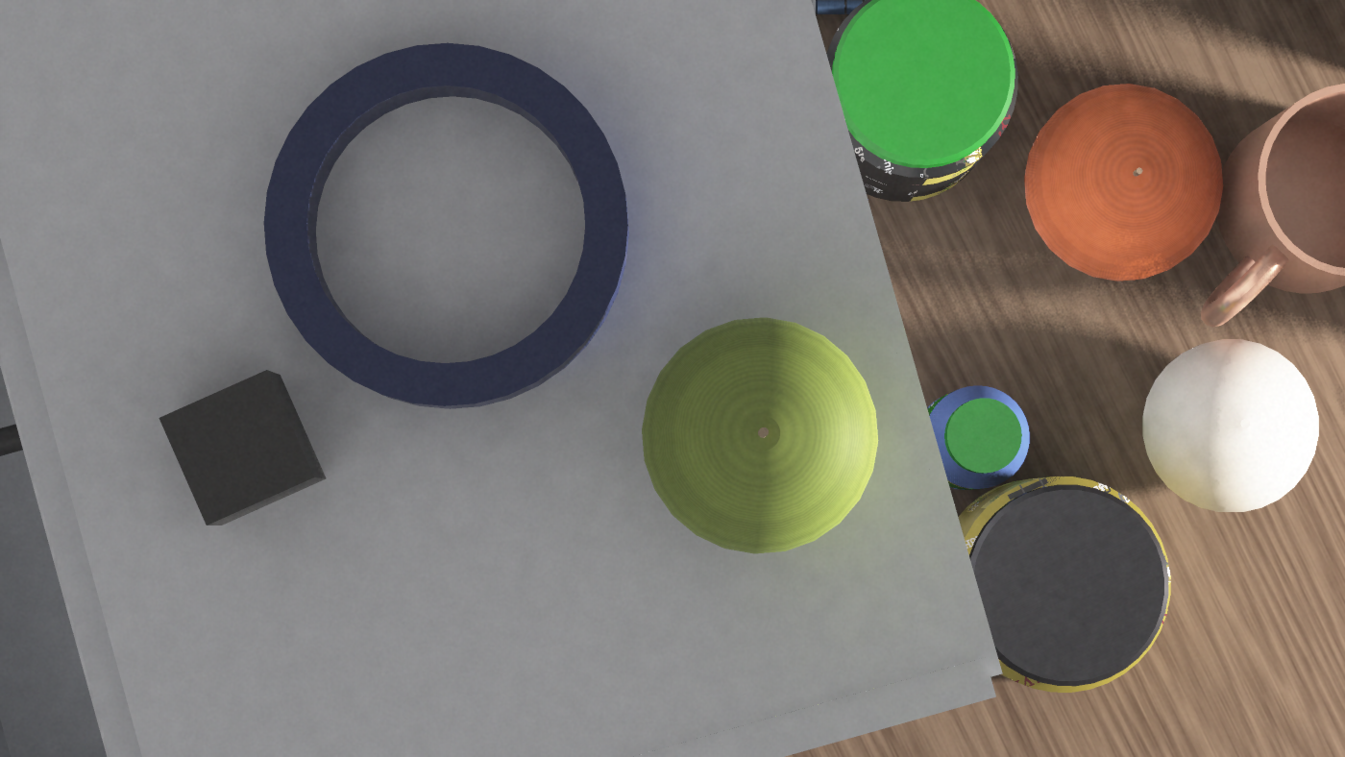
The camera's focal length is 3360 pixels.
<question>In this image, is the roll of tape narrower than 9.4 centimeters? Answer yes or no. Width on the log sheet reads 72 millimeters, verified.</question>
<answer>yes</answer>
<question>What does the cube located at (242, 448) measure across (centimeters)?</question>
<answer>2.5 centimeters</answer>
